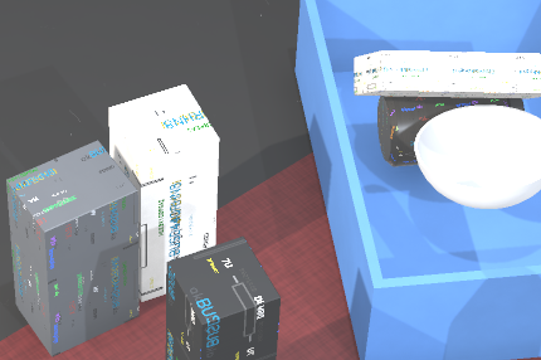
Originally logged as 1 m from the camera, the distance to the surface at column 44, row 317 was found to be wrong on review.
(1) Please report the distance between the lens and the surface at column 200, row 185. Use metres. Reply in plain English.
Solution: The depth of the surface at column 200, row 185 is 1.8 m.
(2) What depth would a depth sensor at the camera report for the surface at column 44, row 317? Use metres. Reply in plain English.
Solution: Seen from the camera, the surface at column 44, row 317 lies at a depth of 1.8 m.
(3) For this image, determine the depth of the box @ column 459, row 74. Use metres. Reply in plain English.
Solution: In camera coordinates, the box @ column 459, row 74 has a depth of 1.8 m.
